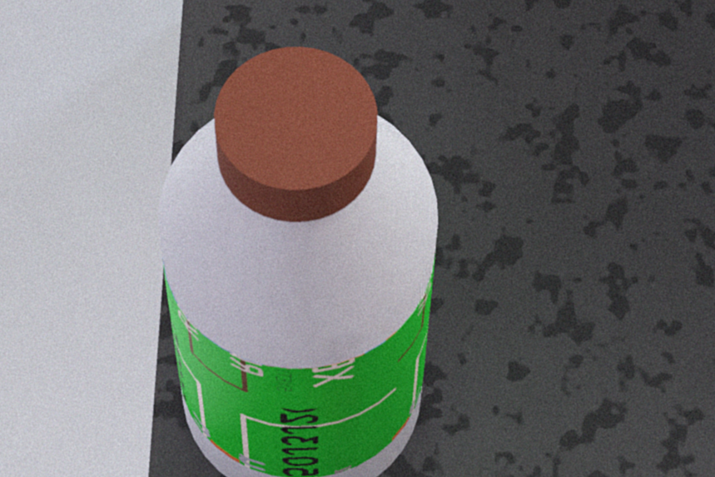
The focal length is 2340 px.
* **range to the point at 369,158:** 43 cm
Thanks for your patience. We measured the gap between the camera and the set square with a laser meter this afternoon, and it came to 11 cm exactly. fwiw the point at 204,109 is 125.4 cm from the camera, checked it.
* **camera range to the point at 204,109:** 125.4 cm
